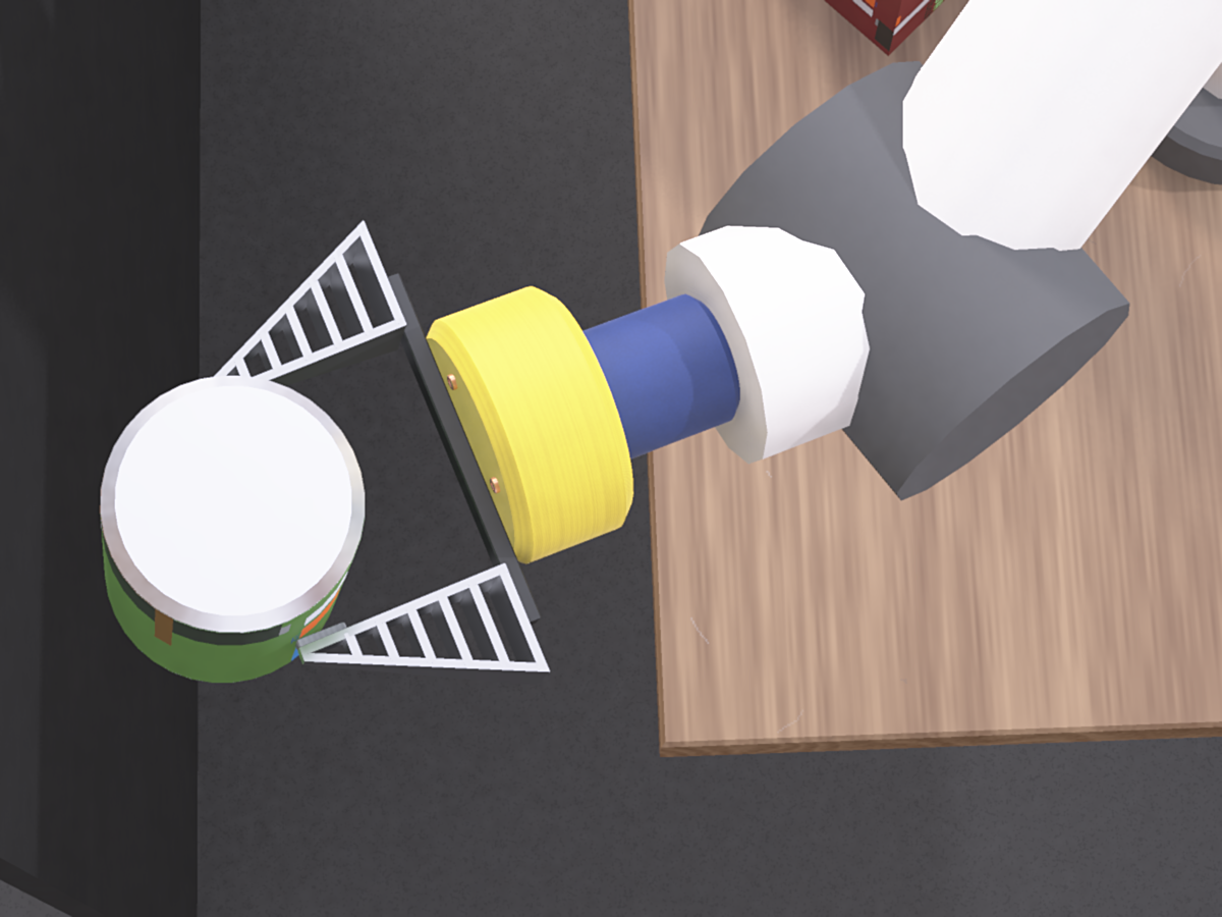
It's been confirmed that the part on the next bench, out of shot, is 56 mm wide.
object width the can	72 mm
